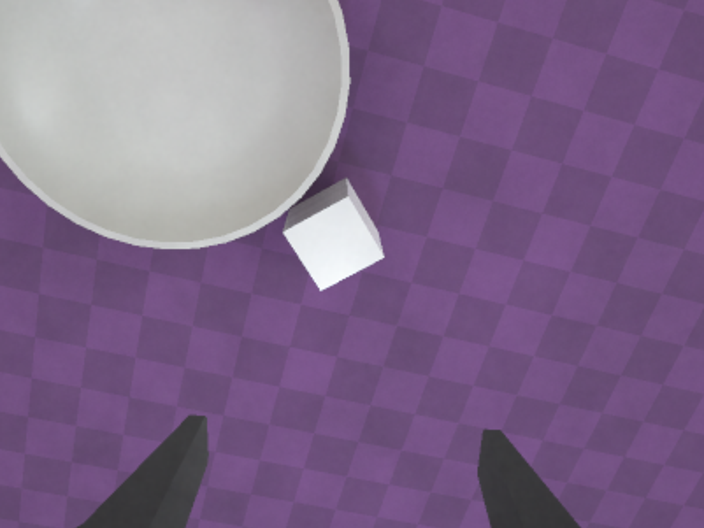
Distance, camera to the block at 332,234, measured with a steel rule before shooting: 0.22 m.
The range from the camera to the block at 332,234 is 0.22 m.
